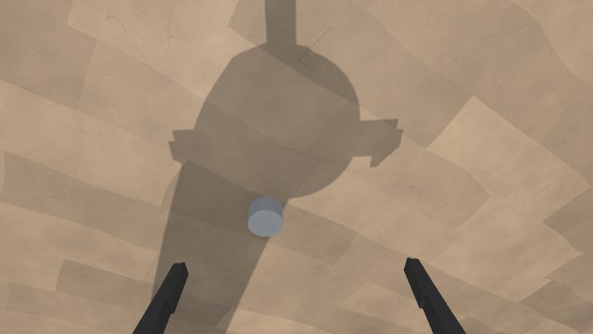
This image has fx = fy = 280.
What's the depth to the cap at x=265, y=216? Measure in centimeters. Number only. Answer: 18.6
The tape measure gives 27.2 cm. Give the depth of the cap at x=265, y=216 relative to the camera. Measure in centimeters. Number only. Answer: 27.2
